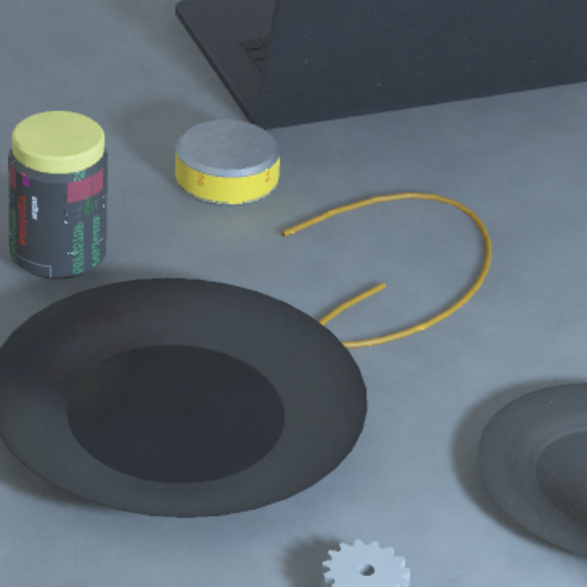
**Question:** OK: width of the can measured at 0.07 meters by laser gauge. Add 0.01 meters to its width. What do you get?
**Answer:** 0.08 meters

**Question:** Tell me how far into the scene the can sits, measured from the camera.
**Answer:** Roughly 1.47 meters

